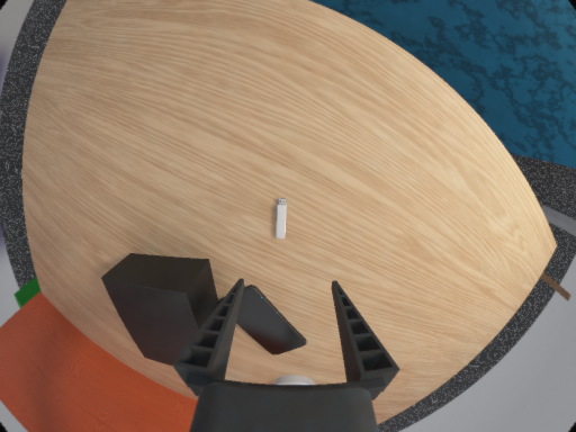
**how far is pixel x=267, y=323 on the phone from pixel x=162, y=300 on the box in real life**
About 6.3 inches.

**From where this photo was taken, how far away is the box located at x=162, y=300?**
About 8.6 inches.

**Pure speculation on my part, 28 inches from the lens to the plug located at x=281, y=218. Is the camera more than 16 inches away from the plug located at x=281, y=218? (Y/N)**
N.

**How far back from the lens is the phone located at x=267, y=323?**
About 12.1 inches.

